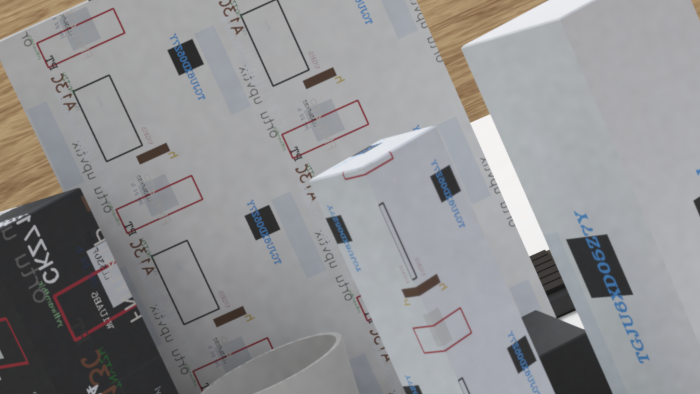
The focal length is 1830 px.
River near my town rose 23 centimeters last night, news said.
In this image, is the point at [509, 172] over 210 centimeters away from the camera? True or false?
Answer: False
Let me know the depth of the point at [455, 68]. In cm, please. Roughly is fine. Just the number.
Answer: 373
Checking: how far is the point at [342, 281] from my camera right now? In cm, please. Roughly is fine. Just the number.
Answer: 97
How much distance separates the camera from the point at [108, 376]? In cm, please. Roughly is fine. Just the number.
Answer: 90
